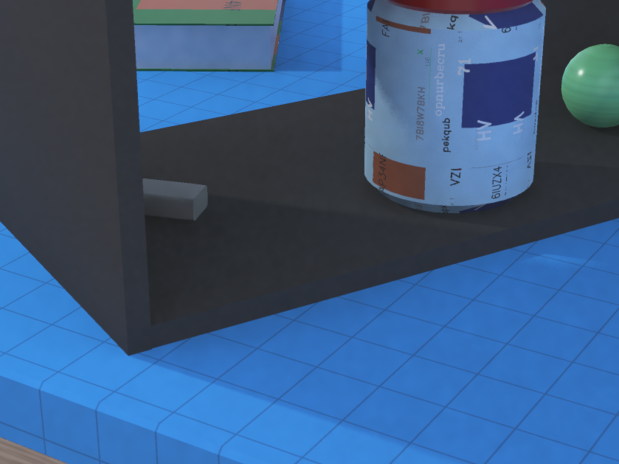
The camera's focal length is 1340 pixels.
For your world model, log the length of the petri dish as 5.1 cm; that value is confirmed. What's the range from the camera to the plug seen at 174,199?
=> 54.5 cm.
